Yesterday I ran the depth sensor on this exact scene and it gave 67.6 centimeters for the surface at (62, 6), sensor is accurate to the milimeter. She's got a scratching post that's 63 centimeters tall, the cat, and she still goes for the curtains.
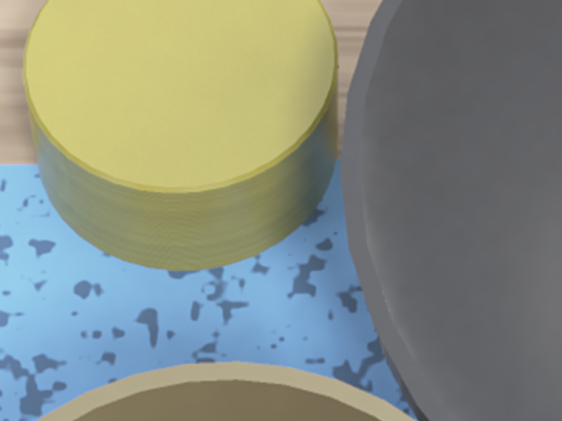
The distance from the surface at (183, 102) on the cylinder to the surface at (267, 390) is 14.3 centimeters.
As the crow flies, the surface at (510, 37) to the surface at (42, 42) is 11.9 centimeters.
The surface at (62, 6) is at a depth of 67.6 centimeters.
